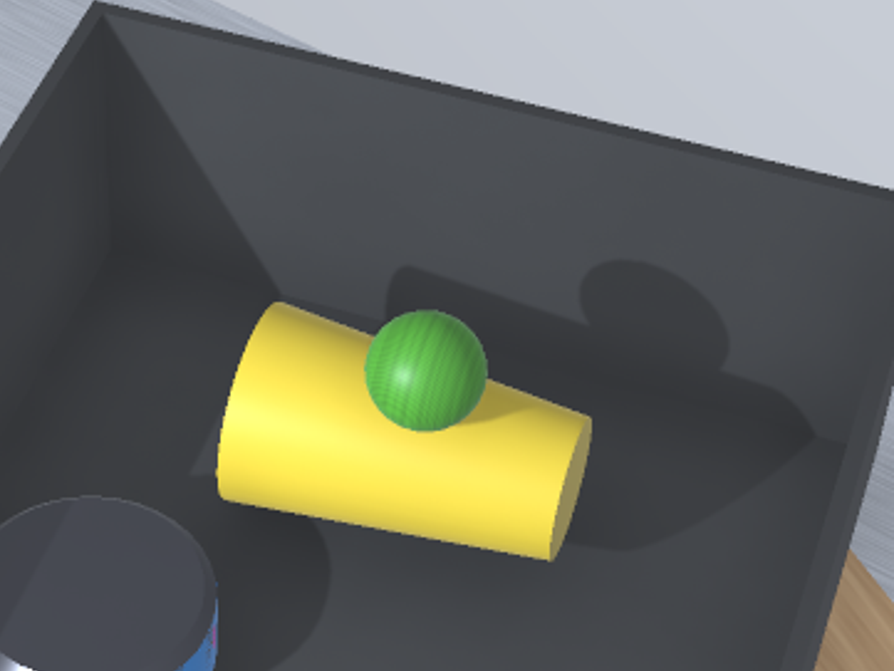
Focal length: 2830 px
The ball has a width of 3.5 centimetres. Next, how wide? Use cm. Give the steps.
Actual size = 3.5 cm (as stated)
No estimate is needed, so the answer is 3.5 cm.
